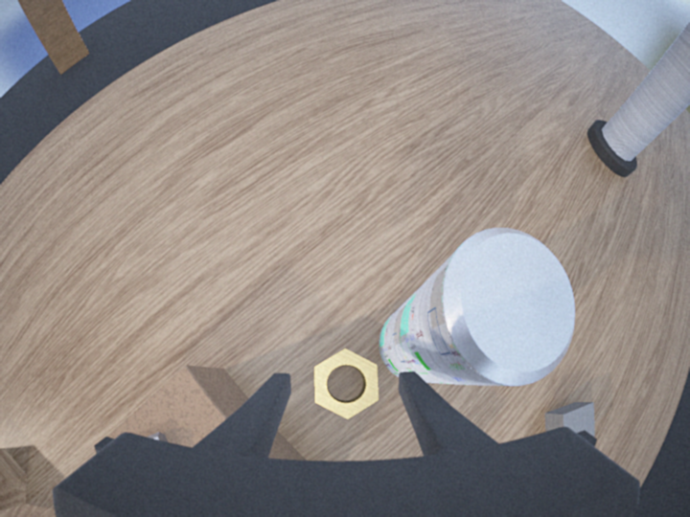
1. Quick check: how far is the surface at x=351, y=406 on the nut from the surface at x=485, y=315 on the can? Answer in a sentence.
The surface at x=351, y=406 on the nut and the surface at x=485, y=315 on the can are 123 mm apart.
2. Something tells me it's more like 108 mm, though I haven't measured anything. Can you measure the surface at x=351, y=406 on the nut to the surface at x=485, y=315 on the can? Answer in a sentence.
Between the surface at x=351, y=406 on the nut and the surface at x=485, y=315 on the can, the distance is 123 mm.
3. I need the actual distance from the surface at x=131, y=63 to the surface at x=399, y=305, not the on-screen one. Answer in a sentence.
The vector from the surface at x=131, y=63 to the surface at x=399, y=305 has a length of 2521 mm.
